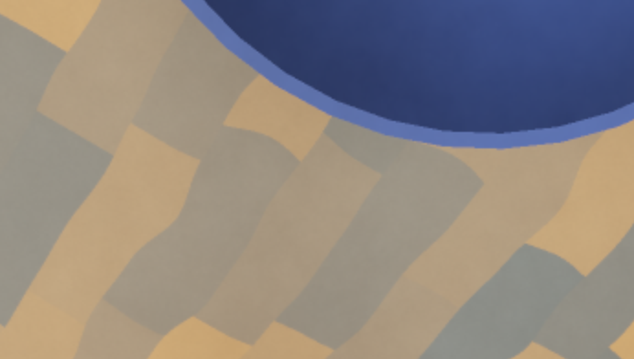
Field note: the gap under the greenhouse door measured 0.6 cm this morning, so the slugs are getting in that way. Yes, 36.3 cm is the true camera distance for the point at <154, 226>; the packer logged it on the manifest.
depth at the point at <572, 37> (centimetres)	27.4
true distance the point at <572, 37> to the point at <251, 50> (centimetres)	8
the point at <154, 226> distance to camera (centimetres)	36.3
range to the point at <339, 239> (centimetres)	35.5
